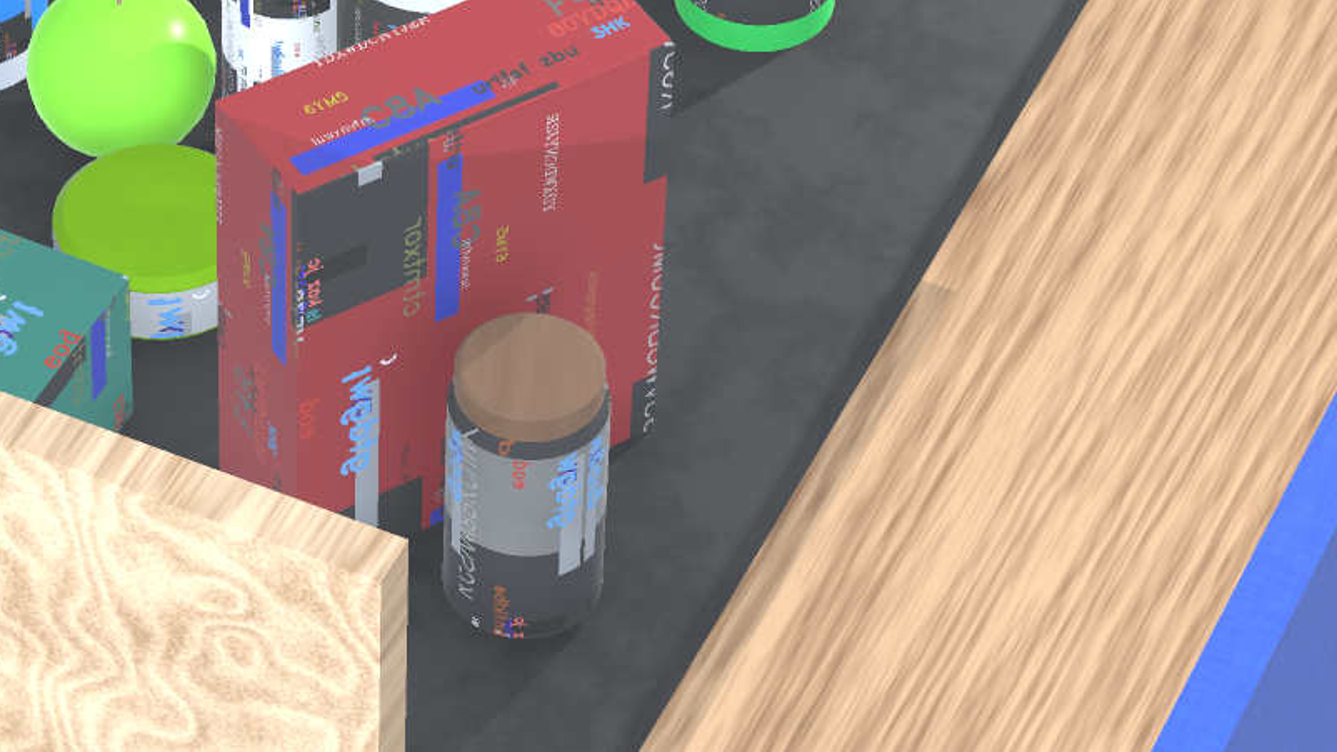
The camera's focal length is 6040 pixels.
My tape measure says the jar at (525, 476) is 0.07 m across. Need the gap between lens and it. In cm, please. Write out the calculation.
True size ≈ 7.0 cm (your figure)
Endpoints: (446, 472), (606, 478)
Size in the image = √((606 - 446)² + (478 - 472)²) = 160 px
Distance from the camera = focal length · true size / size in the image = 6040 · 7.0 / 160 = 264.2 cm
